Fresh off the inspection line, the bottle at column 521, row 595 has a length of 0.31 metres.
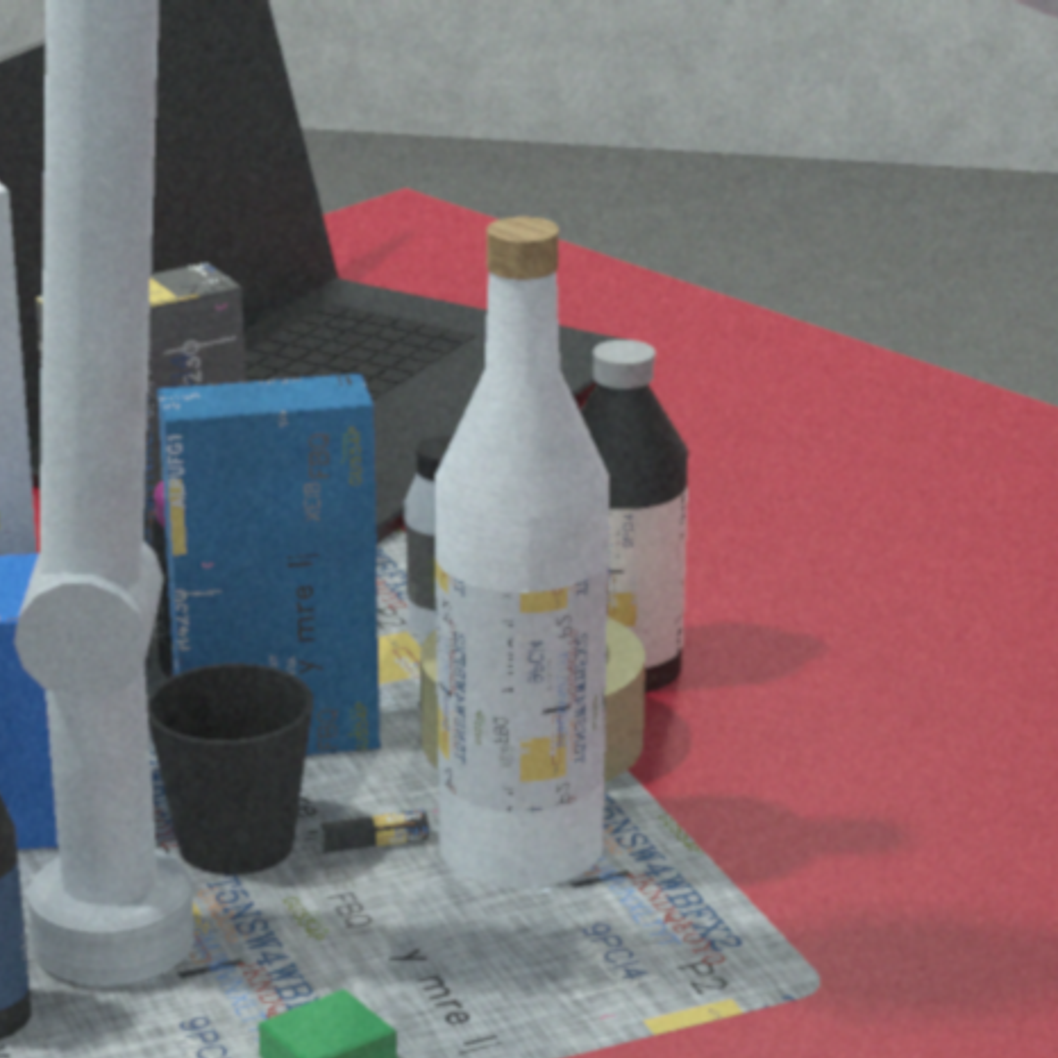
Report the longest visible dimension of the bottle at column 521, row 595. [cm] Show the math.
Real size: about 31.0 cm, as given
There's nothing to calculate: the length is 31.0 cm.
